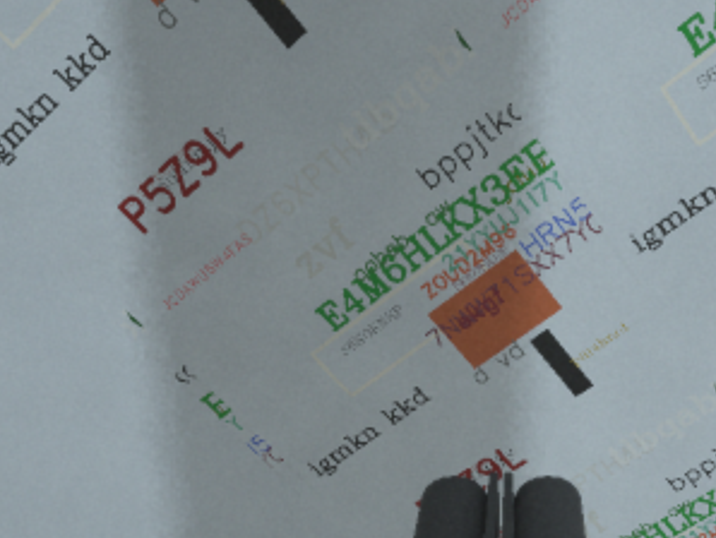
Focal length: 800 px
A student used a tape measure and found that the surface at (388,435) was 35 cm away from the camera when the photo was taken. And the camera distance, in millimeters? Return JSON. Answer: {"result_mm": 350}
